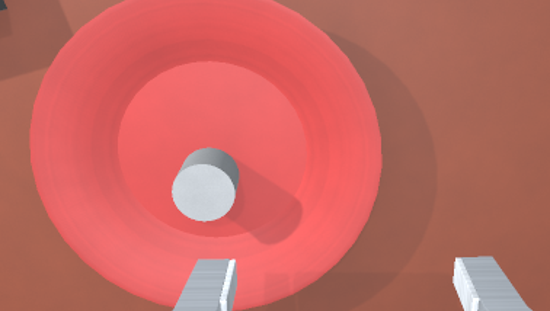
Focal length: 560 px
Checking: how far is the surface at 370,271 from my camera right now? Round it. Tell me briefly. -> The surface at 370,271 sits about 0.33 m away.
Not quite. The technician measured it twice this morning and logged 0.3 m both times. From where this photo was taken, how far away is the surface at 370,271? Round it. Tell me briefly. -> That's 0.3 m.
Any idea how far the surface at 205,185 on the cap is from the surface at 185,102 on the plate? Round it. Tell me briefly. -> It comes to 0.04 m.
